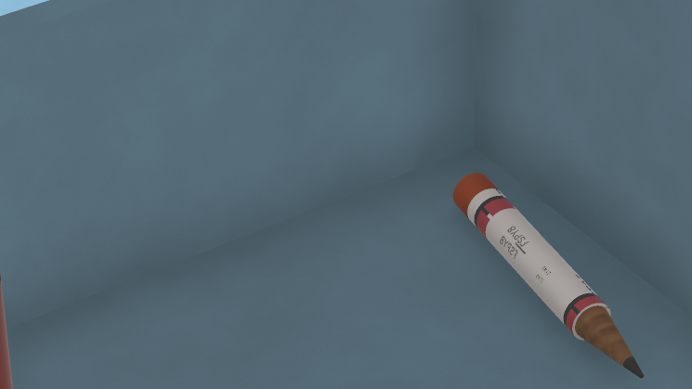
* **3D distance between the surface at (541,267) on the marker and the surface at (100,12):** 217 mm
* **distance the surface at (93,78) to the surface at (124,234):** 82 mm
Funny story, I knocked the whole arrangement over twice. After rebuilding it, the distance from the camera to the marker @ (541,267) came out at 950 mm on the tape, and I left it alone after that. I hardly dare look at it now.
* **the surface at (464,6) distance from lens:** 1003 mm
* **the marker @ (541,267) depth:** 950 mm
